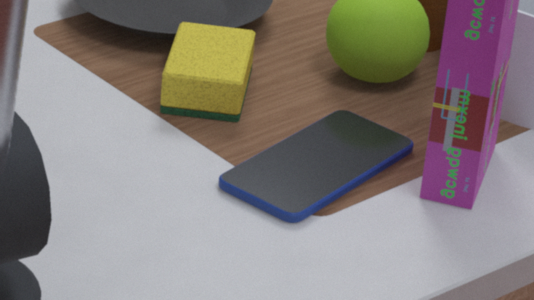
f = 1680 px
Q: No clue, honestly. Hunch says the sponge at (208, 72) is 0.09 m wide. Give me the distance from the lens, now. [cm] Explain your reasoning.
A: True size ≈ 6.4 cm
Opposite edges: (164, 66), (249, 77)
Size in the image = √((249 - 164)² + (77 - 66)²) = 86 px
Distance = focal length × true size / size in the image = 1680 × 6.4 / 86 = 125.0 cm
